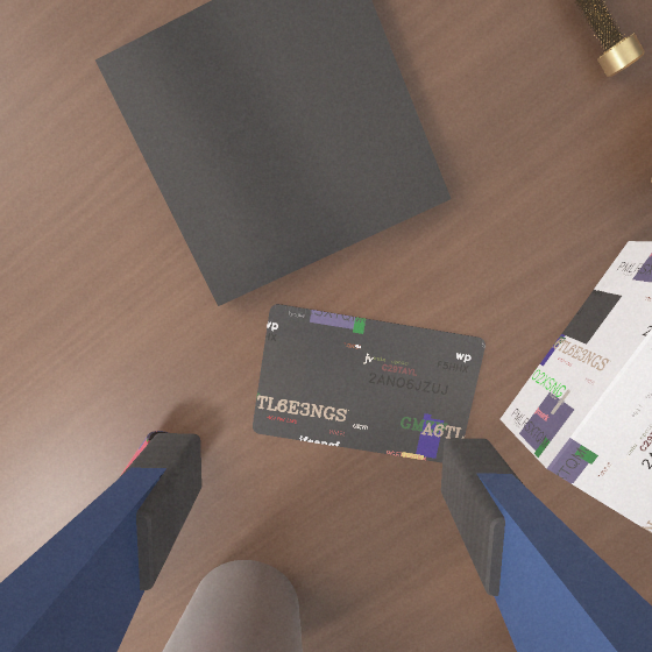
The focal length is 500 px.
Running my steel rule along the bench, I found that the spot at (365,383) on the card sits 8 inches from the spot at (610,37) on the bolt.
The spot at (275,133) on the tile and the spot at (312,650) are 11.7 inches apart.
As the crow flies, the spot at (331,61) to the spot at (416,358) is 6 inches.
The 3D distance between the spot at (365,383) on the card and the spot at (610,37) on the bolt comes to 8 inches.
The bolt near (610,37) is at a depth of 9.2 inches.
